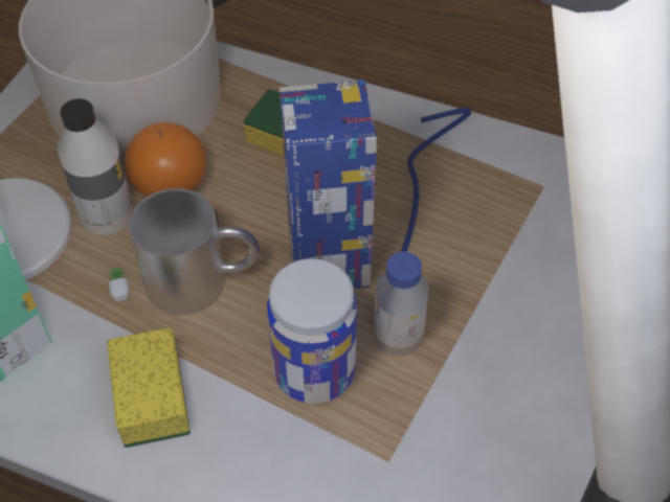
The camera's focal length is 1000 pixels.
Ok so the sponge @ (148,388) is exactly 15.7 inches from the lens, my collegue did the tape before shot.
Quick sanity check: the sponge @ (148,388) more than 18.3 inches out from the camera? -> no
